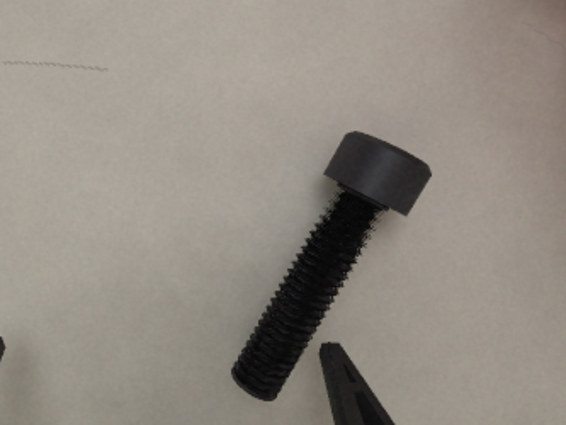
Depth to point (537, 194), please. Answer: 159 mm
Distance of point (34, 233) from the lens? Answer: 140 mm
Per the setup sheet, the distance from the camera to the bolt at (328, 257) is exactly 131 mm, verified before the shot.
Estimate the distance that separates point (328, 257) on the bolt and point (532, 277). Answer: 67 mm
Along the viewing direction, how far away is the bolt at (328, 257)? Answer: 131 mm
